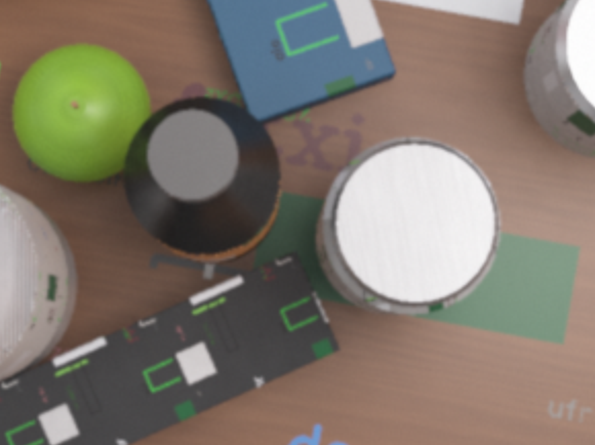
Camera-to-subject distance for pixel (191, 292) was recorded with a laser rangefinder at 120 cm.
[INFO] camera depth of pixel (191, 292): 120 cm
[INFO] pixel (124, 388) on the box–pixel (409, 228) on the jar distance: 22.3 cm
